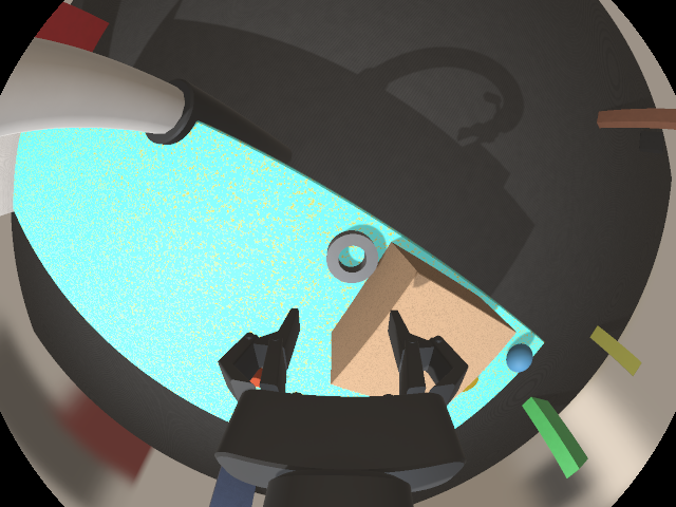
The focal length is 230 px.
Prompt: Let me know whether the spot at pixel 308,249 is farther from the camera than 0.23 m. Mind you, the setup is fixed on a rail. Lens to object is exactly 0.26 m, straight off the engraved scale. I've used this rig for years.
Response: Yes

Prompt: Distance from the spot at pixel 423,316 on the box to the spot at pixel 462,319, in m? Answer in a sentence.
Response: I get 0.04 m.

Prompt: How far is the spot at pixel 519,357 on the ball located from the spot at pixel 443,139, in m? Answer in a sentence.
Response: I get 0.82 m.

